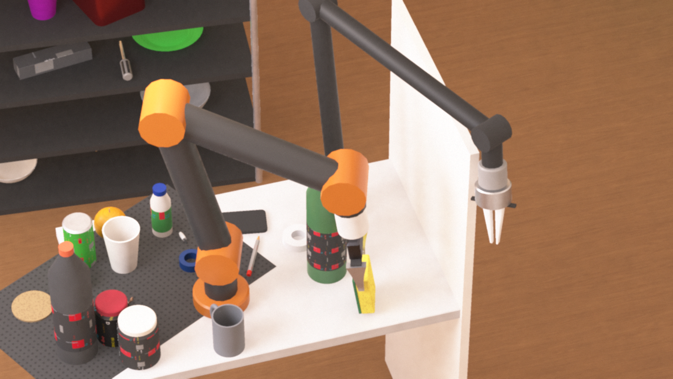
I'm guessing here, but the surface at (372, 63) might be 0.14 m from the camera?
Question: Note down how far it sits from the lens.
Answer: Approx. 6.82 m.

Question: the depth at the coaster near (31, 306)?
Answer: Approx. 5.16 m.

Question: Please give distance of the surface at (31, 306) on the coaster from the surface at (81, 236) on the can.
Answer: Approx. 0.18 m.

